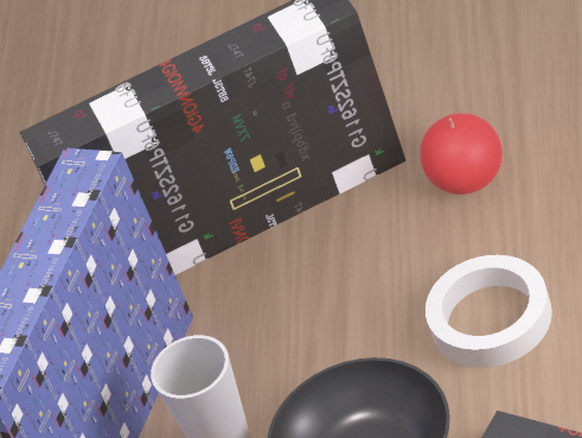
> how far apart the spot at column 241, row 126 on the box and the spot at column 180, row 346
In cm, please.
approx 23cm
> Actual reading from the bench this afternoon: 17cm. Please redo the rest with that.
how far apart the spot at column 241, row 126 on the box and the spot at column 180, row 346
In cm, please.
That's given as 17cm.
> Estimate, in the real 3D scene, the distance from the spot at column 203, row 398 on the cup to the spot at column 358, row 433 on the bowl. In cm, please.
It comes to 11cm.
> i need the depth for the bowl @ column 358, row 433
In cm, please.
The depth is 171cm.
